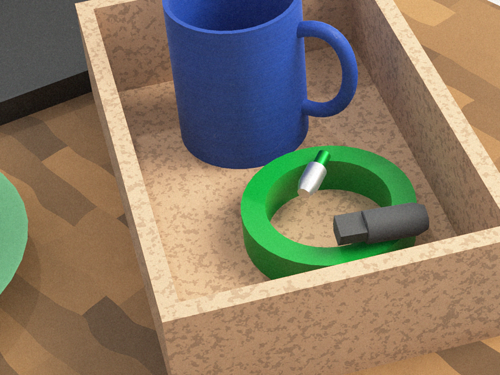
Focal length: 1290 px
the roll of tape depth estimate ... 806 millimetres
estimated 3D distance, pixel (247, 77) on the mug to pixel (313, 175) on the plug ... 72 millimetres
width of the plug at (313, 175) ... 13 millimetres
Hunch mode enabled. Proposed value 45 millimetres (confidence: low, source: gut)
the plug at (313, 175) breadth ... 13 millimetres
